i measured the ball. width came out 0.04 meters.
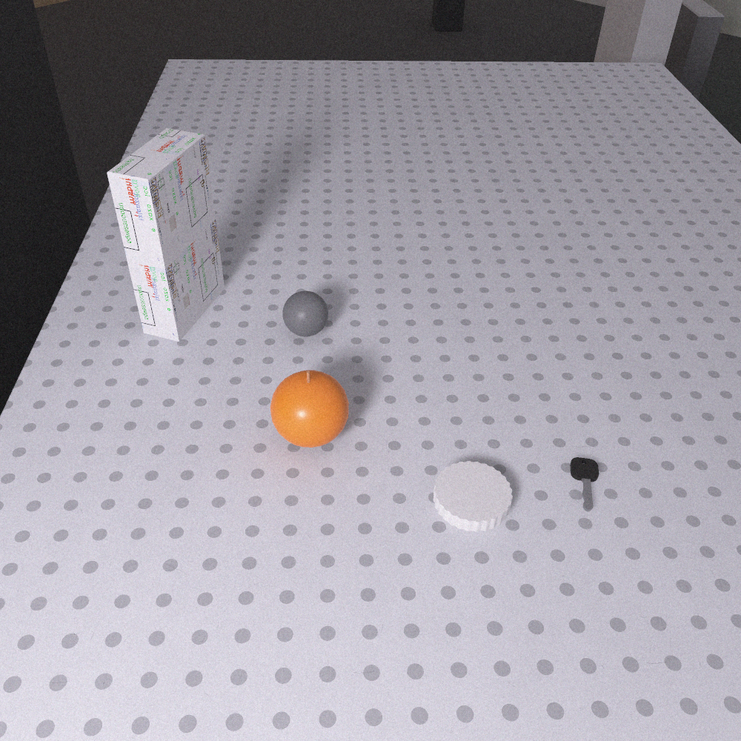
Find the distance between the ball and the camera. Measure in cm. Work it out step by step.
Actual size = 4.0 cm, as given
Edges: (282, 313), (327, 313)
Size in pixels = 327 − 282 = 45 px
Focal length ≈ 740 px
Distance from the camera = focal length × actual size / size in pixels = 740 × 4.0 / 45 = 65.8 cm
